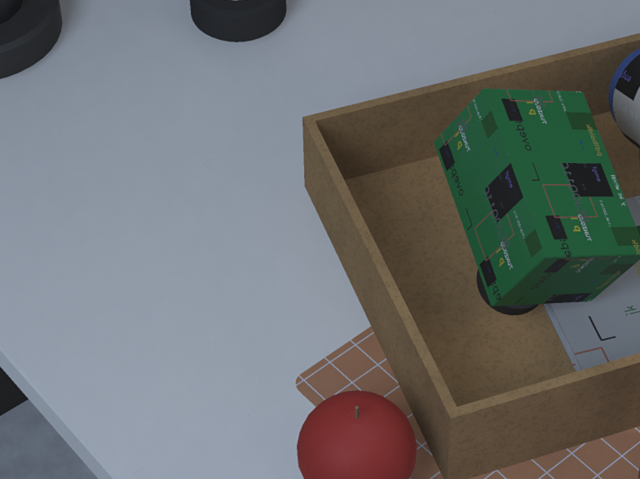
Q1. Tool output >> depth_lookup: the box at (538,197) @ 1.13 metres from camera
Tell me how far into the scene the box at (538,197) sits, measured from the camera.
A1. 1.13 metres

